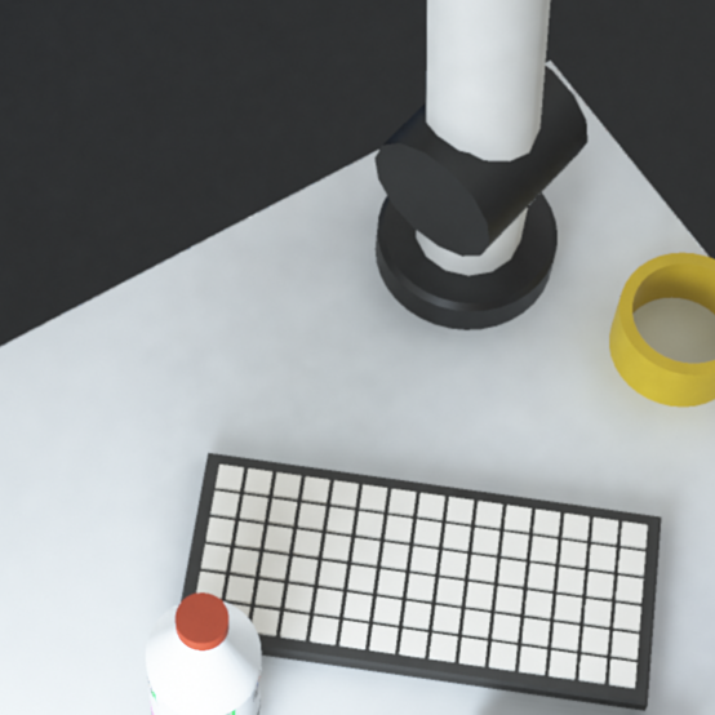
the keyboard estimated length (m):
0.3
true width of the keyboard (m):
0.13
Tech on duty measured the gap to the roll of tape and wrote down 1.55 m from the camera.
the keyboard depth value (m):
1.44
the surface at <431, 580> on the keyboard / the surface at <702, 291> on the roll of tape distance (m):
0.29
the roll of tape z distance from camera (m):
1.55
